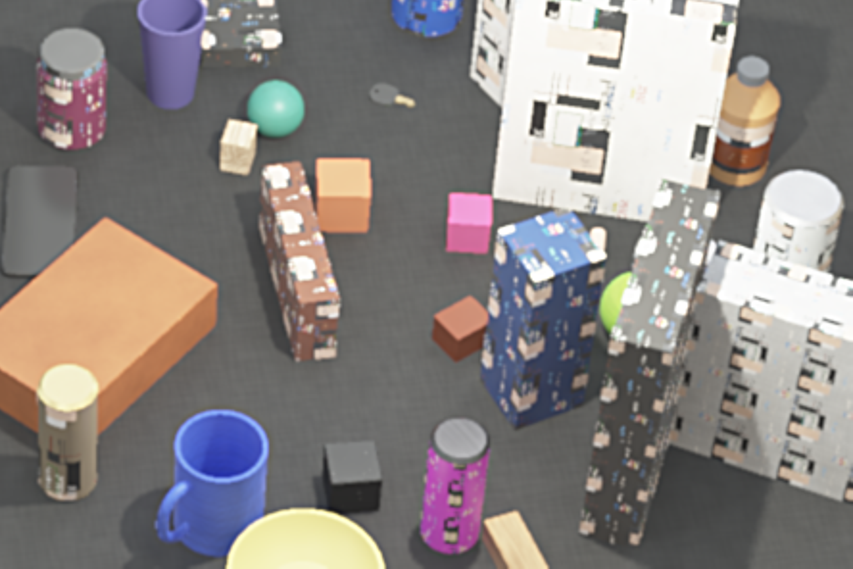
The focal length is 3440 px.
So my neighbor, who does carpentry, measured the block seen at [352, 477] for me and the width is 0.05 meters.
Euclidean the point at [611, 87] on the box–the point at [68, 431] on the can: 0.61 meters
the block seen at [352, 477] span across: 0.05 meters
